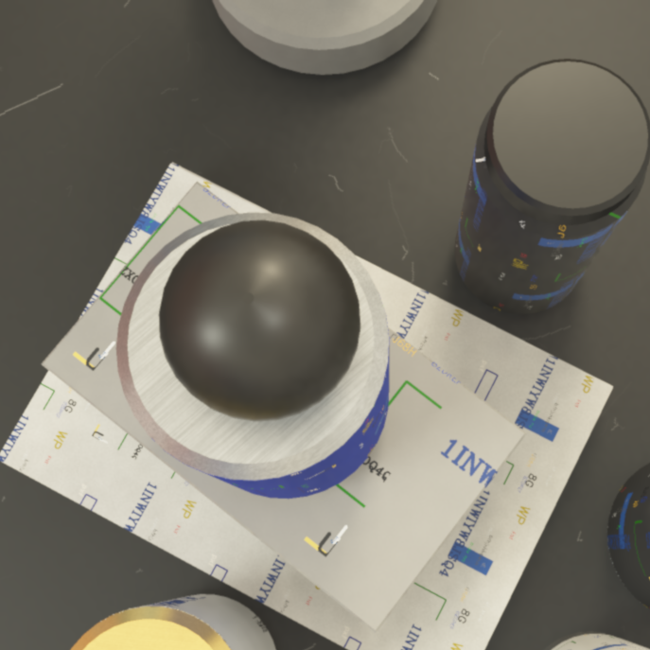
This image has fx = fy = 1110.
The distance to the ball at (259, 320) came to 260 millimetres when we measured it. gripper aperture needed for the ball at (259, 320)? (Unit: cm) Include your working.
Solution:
Distance ≈ 26.0 cm (given)
Edge pixels: (165, 283), (352, 358)
Span in pixels = √((352 - 165)² + (358 - 283)²) = 201 px
True span = distance · span in pixels / focal length = 26.0 · 201 / 1110 = 4.7 cm
